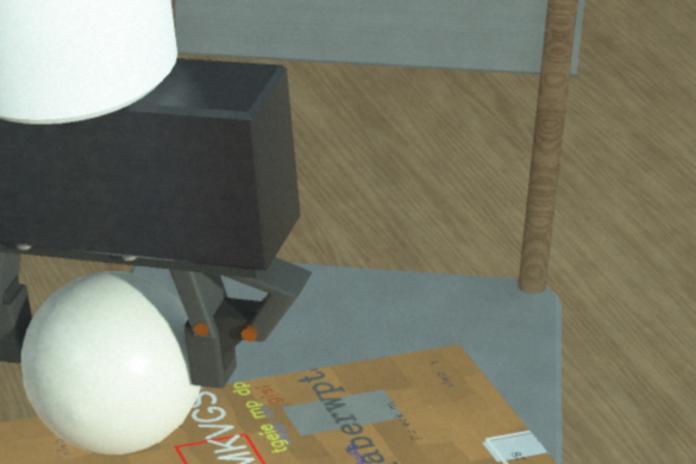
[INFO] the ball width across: 51 millimeters
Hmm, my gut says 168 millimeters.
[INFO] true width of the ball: 51 millimeters
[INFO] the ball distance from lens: 692 millimeters
